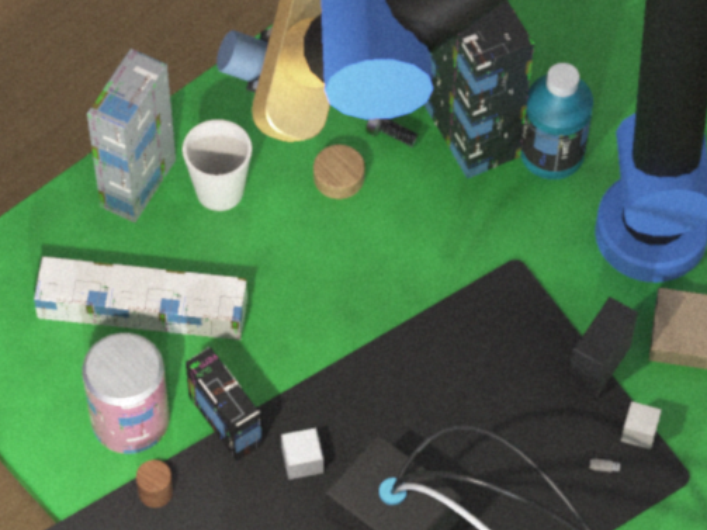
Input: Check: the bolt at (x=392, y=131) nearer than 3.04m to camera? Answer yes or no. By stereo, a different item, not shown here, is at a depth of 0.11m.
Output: yes
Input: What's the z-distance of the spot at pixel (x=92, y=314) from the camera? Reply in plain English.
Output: Measured from the camera, the spot at pixel (x=92, y=314) is 2.53m away.
